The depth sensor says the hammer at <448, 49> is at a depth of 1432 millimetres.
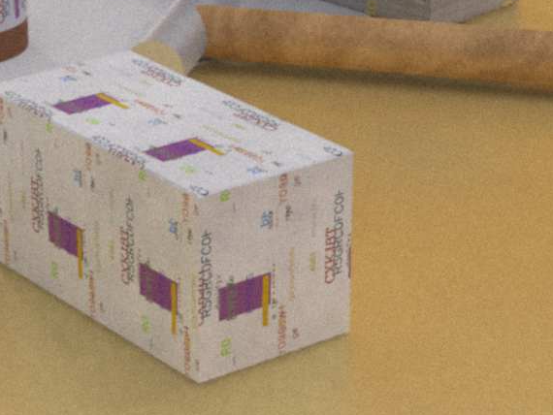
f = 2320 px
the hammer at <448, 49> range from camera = 1432 millimetres
